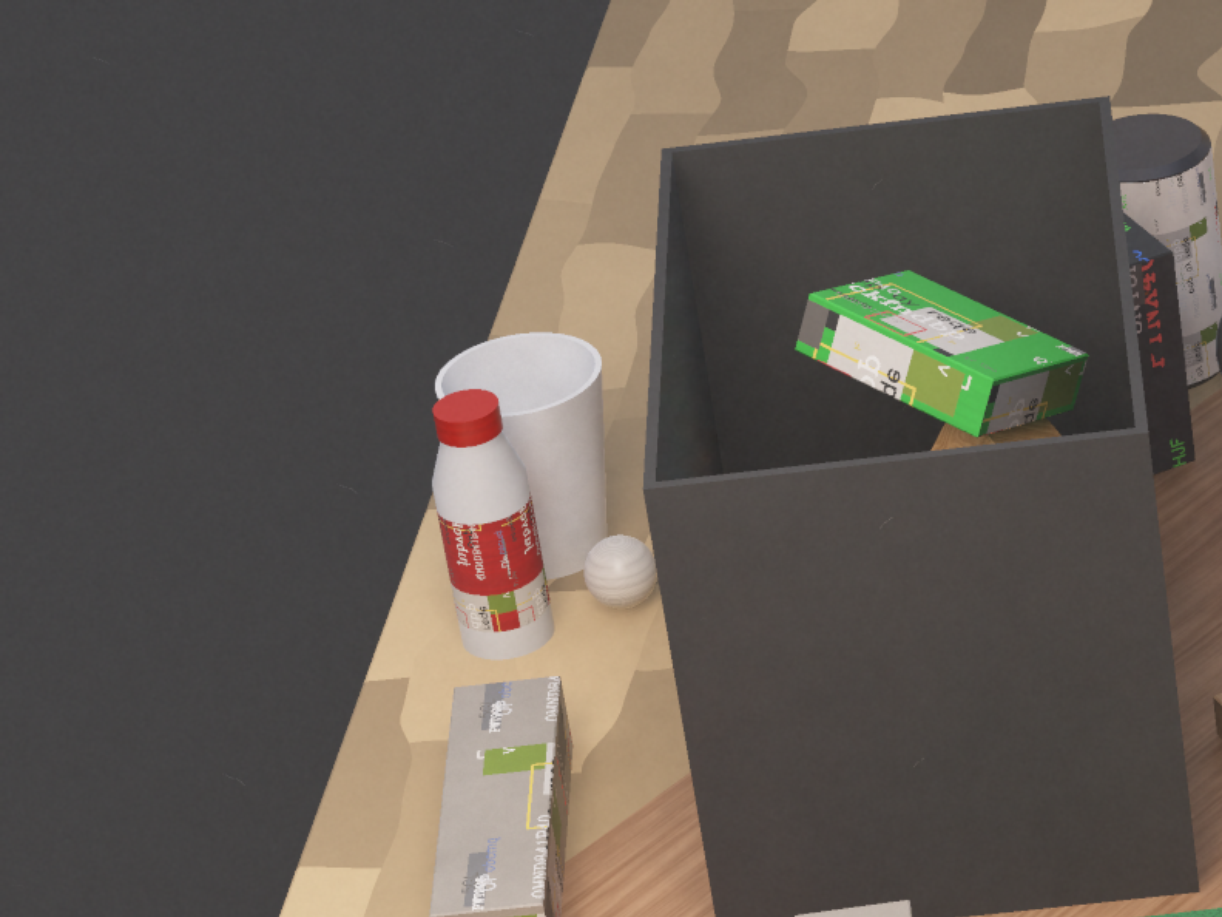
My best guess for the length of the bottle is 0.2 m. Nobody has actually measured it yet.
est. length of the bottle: 0.13 m.
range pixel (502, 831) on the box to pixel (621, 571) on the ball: 0.23 m.
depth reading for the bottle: 2.33 m.
